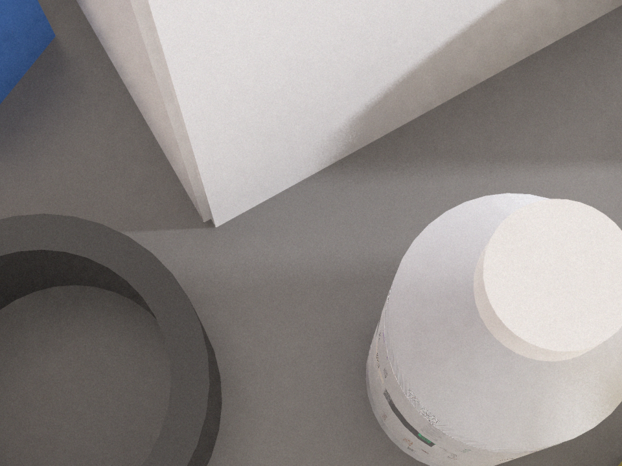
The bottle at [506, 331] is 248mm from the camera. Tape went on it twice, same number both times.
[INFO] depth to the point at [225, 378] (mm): 414
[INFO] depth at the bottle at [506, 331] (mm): 248
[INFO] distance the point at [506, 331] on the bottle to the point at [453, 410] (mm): 46
